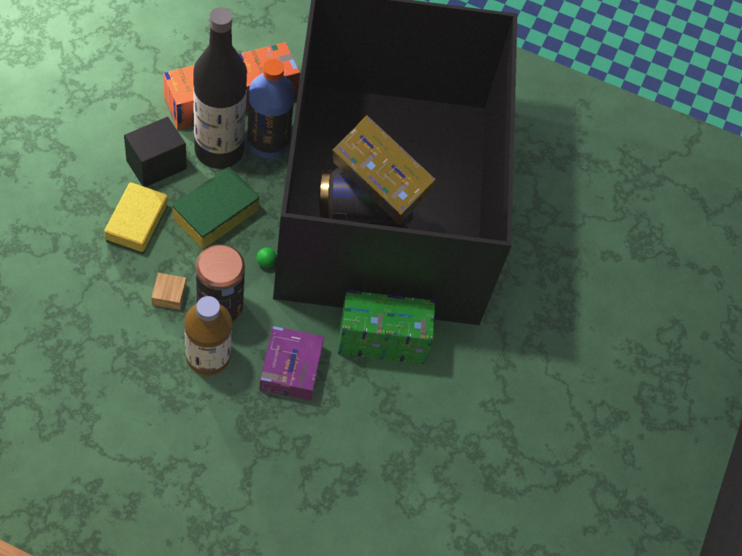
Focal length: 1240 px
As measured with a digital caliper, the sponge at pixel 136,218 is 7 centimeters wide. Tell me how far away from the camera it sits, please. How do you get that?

Actual size: about 7.0 cm (given)
Endpoints: (116, 208), (156, 228)
Size in the image = sqrt((156 - 116)^2 + (228 - 208)^2) = 45 px
Distance from the camera = focal length * actual size / size in the image = 1240 * 7.0 / 45 = 192.9 cm
